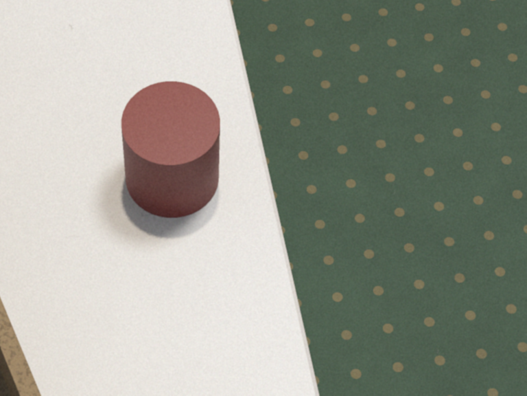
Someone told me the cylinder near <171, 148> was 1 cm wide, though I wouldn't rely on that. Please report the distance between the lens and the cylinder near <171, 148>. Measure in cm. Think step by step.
Physical span: about 4.4 cm
Endpoints: (123, 149), (219, 149)
Span in pixels = 219 - 123 = 96 px
Focal length: about 1530 px
Distance = focal length * physical span / span in pixels = 1530 * 4.4 / 96 = 70.1 cm
